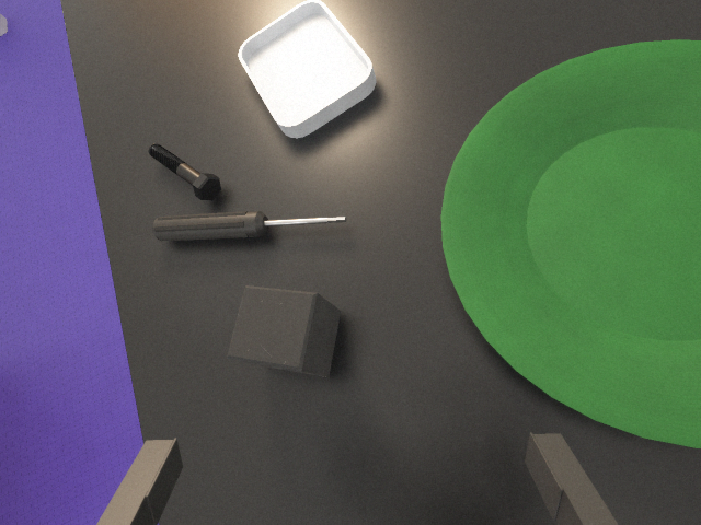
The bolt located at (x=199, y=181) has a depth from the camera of 25.1 cm.
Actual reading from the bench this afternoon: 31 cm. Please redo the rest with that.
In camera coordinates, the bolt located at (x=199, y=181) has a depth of 31 cm.
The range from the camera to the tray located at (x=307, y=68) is 34 cm.
